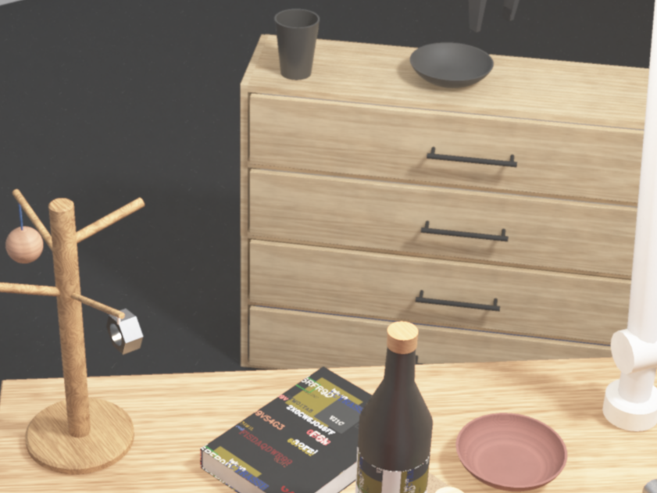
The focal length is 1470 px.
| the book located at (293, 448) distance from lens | 170 cm |
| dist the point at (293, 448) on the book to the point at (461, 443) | 20 cm |
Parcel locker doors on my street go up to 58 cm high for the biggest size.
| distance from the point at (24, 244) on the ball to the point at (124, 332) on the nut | 23 cm |
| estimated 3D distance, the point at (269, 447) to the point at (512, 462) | 29 cm |
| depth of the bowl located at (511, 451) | 175 cm |
